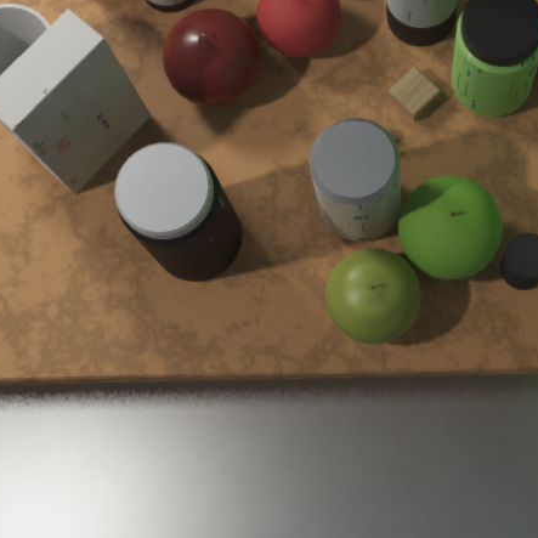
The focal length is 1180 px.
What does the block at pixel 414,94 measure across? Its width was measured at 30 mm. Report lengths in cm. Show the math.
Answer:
Physical span ≈ 3.0 cm (given)
So the width is 3.0 cm.
